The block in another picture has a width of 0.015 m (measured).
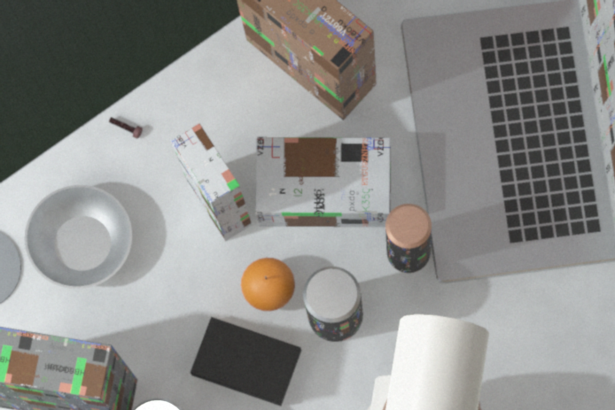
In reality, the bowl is 0.13 m wide.
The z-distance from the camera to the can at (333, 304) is 2.3 m.
